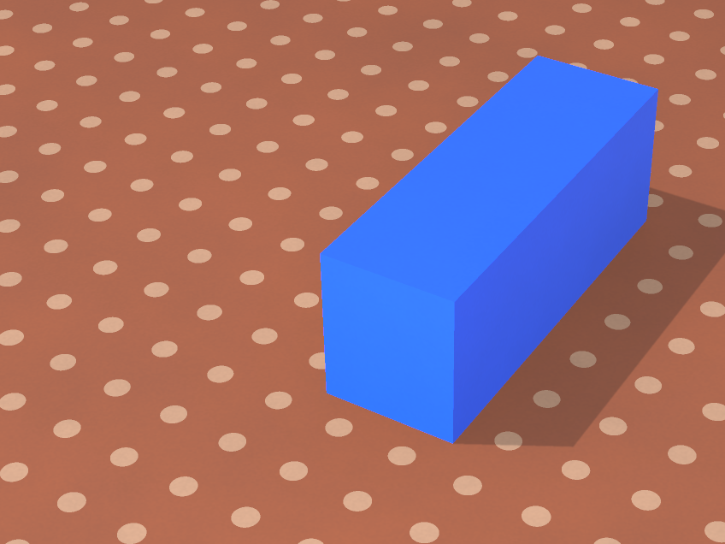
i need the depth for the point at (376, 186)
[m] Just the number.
0.422

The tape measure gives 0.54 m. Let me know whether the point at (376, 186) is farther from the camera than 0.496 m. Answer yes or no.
Yes.

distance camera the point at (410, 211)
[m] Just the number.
0.447

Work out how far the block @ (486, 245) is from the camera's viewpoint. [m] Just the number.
0.434

